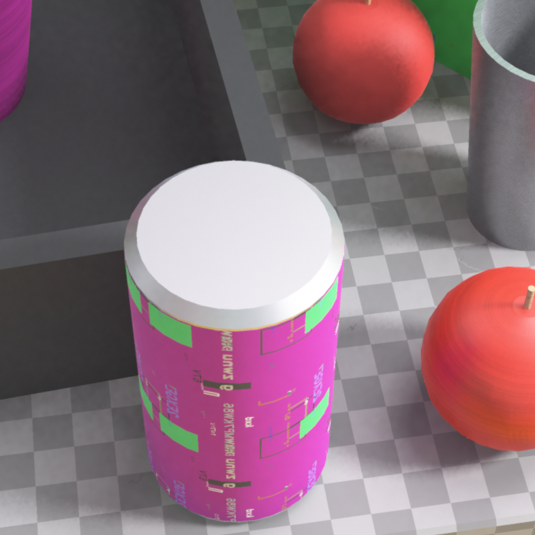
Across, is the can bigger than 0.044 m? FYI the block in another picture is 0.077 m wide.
Yep
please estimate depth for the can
0.383 m
